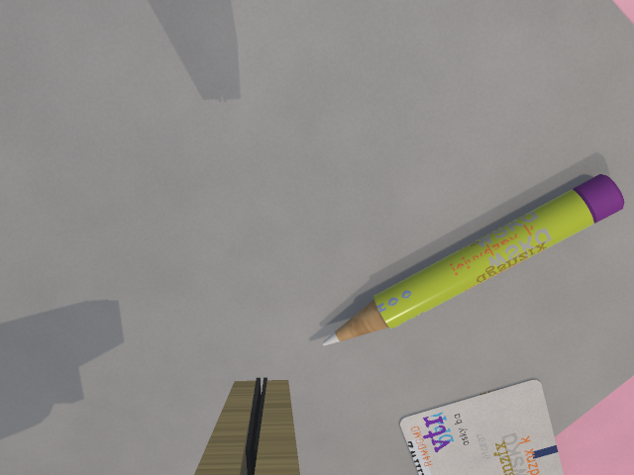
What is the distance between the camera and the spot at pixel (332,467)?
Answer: 0.217 m
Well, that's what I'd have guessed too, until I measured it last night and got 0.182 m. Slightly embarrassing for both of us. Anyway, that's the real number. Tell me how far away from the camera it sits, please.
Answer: 0.182 m
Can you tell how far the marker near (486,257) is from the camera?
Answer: 0.143 m
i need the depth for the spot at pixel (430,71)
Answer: 0.134 m
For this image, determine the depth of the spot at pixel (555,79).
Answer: 0.136 m
